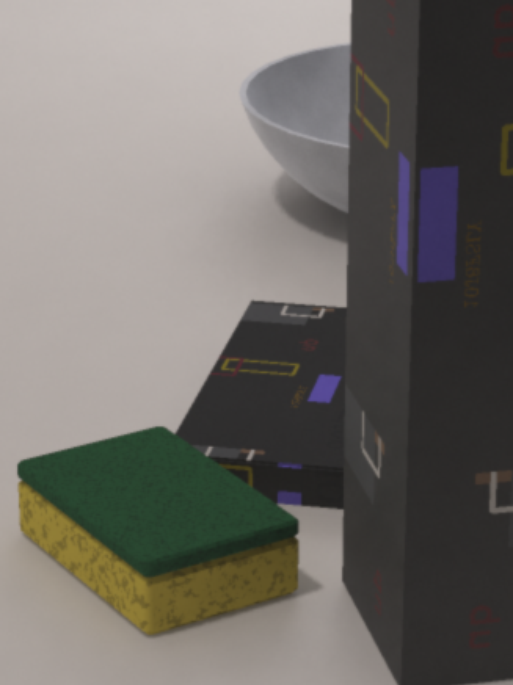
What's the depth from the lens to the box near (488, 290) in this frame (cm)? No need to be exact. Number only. 69
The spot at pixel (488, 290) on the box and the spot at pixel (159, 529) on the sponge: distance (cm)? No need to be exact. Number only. 15
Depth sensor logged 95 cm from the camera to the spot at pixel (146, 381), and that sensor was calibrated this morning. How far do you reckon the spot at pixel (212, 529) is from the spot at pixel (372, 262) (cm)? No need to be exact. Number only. 11
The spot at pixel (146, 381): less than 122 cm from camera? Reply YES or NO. YES
